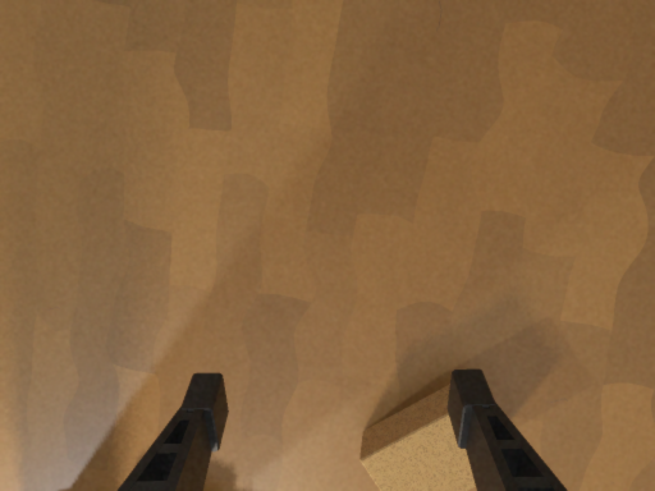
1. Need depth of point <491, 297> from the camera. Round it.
~27 cm
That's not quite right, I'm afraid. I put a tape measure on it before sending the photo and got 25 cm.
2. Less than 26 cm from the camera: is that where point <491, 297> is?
yep
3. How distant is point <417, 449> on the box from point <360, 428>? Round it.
~4 cm
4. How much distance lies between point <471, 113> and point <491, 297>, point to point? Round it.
~9 cm
